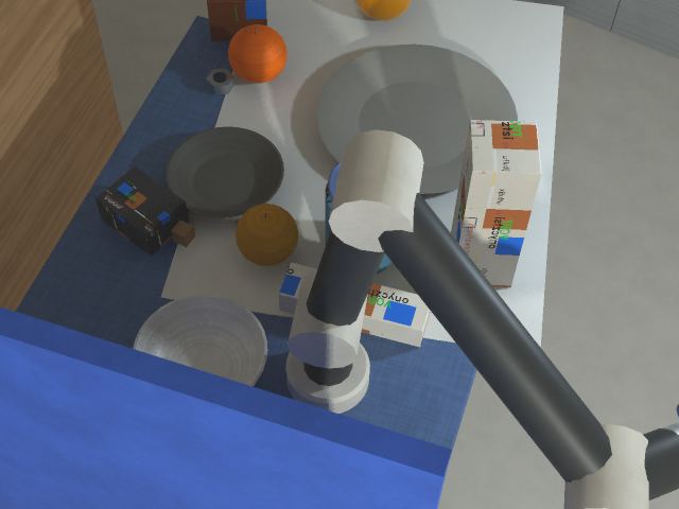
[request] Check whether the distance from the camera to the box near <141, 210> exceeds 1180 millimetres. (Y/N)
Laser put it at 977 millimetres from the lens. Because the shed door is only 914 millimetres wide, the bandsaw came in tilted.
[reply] N
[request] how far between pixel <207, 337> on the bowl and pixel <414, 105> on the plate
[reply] ~346 millimetres
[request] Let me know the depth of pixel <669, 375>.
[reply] ~1568 millimetres
